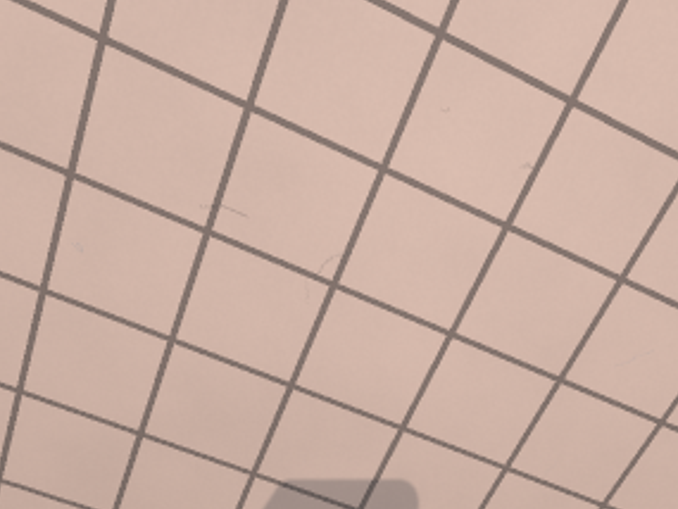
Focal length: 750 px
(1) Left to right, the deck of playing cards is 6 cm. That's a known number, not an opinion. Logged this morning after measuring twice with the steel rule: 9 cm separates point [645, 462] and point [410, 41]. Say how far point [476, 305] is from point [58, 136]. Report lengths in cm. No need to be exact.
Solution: 7 cm
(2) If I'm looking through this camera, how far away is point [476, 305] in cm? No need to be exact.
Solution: 13 cm
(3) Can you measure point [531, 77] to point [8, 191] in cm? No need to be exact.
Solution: 9 cm
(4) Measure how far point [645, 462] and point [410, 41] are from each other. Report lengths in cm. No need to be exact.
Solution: 9 cm
